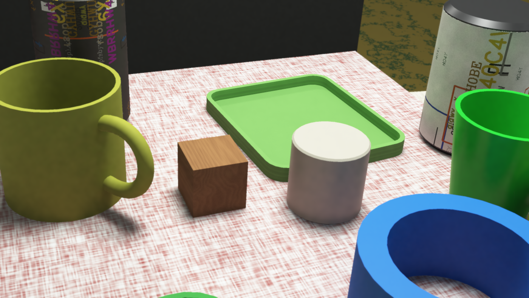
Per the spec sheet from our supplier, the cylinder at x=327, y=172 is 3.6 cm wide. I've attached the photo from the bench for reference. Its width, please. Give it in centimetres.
Width-wise, the cylinder at x=327, y=172 comes in at 3.6 cm.
